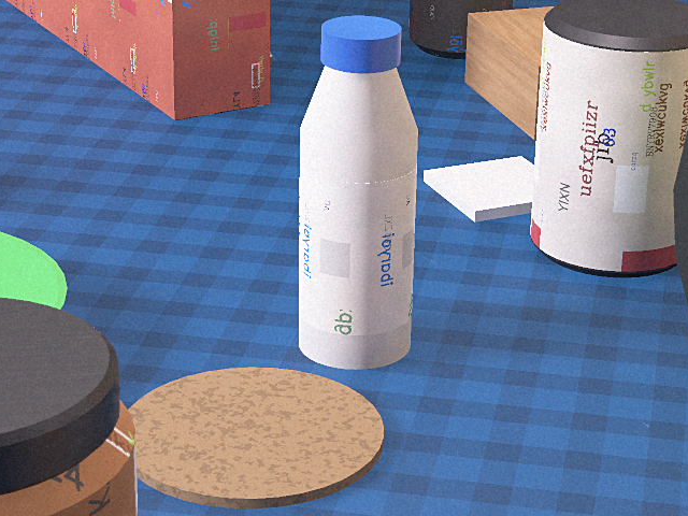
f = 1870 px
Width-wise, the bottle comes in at 44 mm.
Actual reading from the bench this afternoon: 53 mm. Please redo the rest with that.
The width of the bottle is 53 mm.
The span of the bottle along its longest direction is 165 mm.
